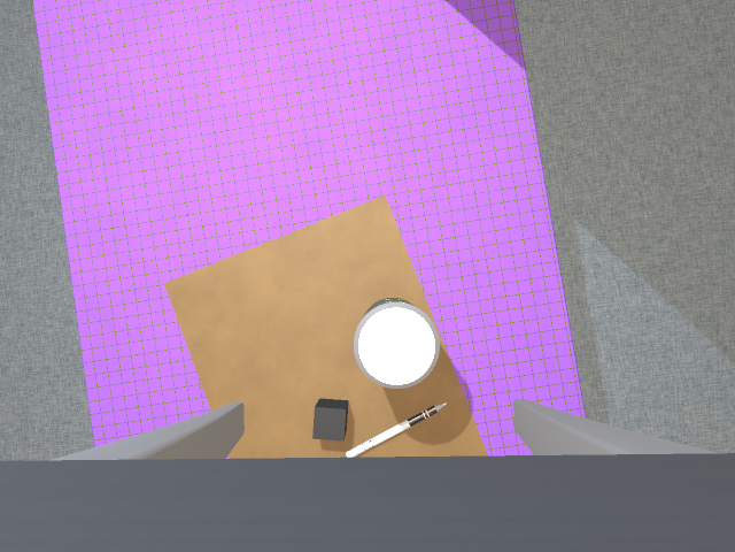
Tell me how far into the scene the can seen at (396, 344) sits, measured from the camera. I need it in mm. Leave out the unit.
305
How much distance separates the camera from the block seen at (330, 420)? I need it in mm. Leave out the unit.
396
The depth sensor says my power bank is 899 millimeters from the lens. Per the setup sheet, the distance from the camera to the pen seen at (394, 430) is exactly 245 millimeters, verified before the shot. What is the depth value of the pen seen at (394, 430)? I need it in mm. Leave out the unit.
245
